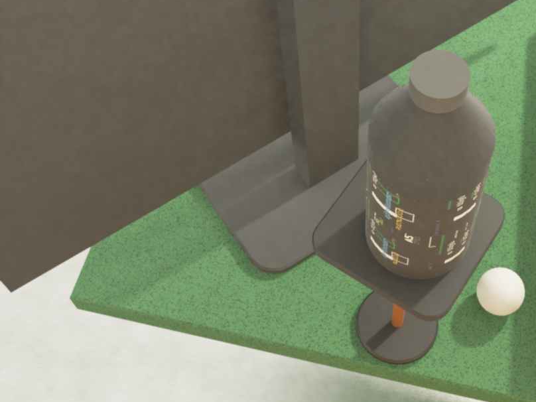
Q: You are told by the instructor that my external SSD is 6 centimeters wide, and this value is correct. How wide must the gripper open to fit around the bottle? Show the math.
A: Depth ≈ 47.4 cm
Opposite edges: (367, 162), (489, 166)
Apparent size = √((489 − 367)² + (166 − 162)²) = 122 px
Focal length ≈ 870 px
Physical size = depth × apparent size / focal length = 47.4 × 122 / 870 = 6.6 cm
